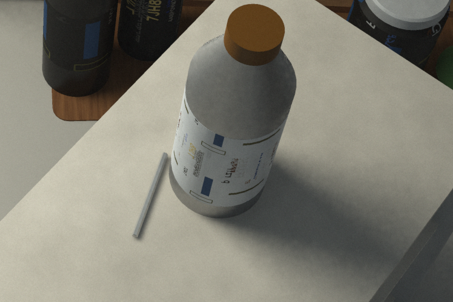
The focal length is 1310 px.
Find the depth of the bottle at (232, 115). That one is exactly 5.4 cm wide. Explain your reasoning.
Physical size = 5.4 cm, as given
Edge pixels: (182, 100), (286, 121)
Size in the image = √((286 - 182)² + (121 - 100)²) = 106 px
Distance = focal length · physical size / size in the image = 1310 · 5.4 / 106 = 66.7 cm
